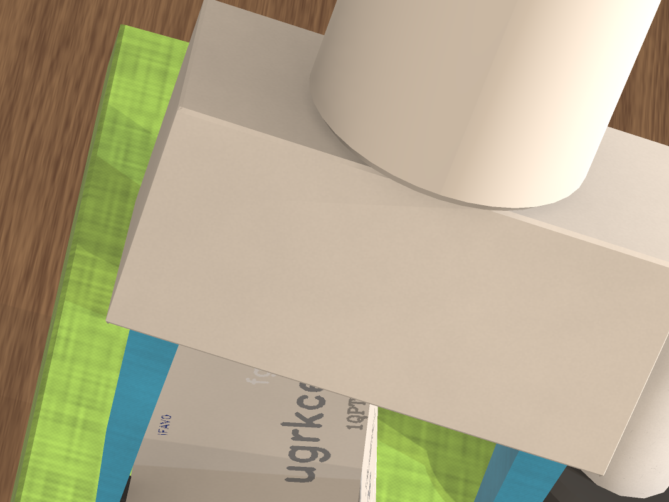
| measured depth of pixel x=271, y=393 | 867 mm |
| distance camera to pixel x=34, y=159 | 2677 mm |
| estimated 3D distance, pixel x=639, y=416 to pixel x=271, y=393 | 365 mm |
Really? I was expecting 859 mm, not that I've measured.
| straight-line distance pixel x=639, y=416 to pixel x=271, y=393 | 365 mm |
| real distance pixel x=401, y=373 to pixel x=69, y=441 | 473 mm |
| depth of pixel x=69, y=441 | 1225 mm |
